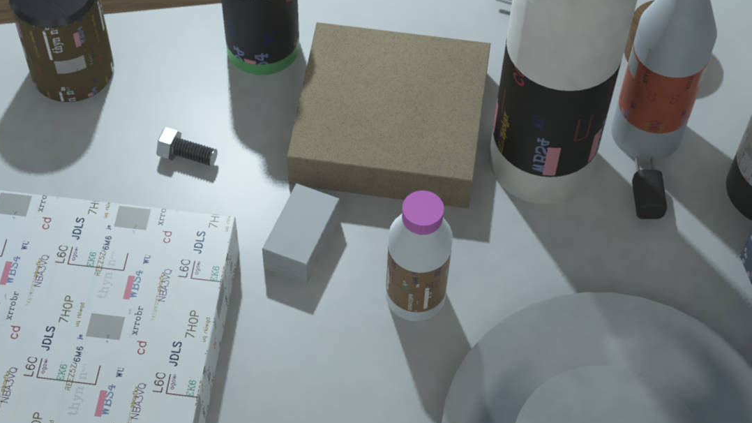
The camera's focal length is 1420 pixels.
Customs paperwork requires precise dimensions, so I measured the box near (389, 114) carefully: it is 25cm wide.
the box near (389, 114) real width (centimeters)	25
